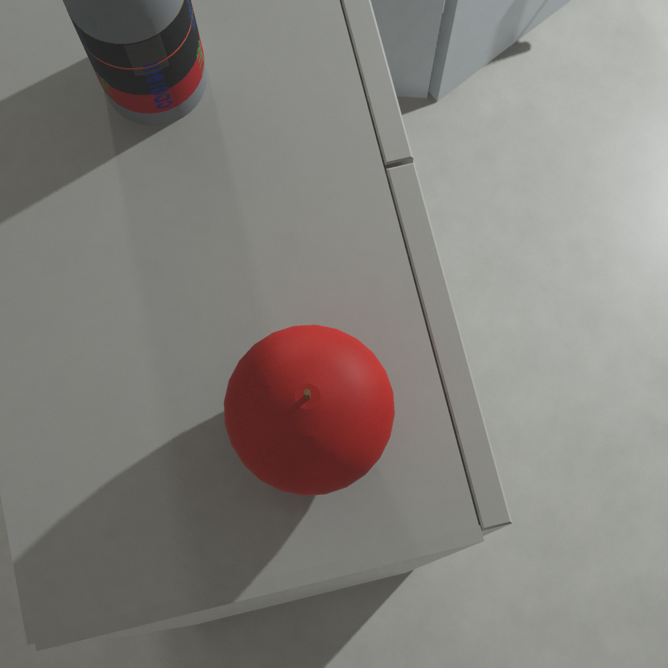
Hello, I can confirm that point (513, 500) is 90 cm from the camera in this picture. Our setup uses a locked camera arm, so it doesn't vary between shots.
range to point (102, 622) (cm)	41.1
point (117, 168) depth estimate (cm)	44.8
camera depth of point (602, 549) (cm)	89.2
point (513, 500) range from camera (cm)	90
